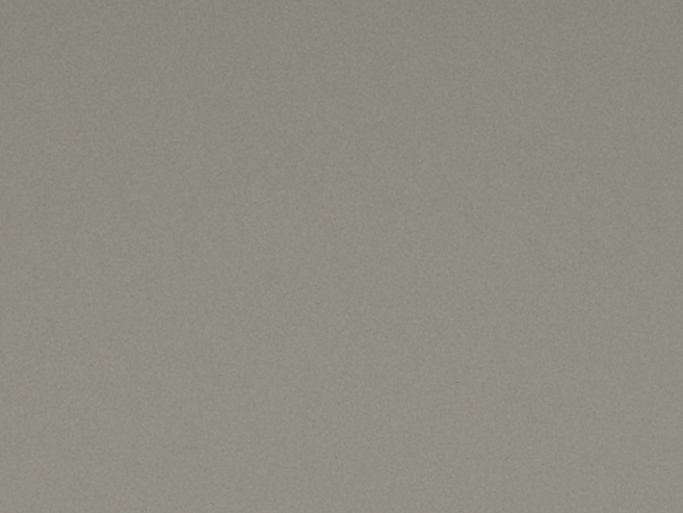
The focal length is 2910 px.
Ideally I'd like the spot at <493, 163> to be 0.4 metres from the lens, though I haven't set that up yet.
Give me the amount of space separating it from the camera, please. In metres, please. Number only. 2.6
